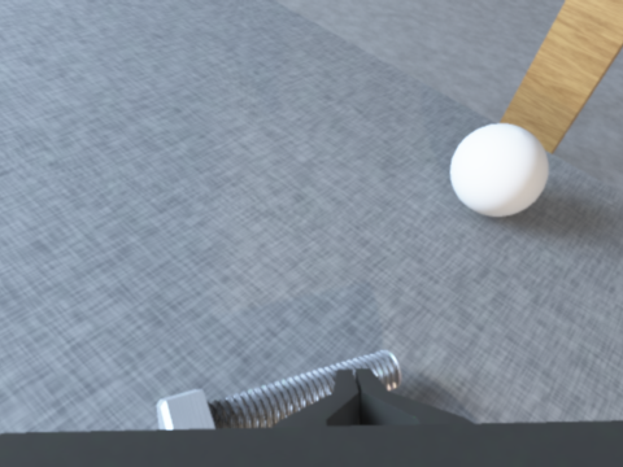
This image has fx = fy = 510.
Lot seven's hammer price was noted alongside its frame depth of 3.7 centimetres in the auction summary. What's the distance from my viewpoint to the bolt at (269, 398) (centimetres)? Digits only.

22.2

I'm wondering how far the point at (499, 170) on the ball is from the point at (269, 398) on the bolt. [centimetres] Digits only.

21.9

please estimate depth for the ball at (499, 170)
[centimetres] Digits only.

34.4

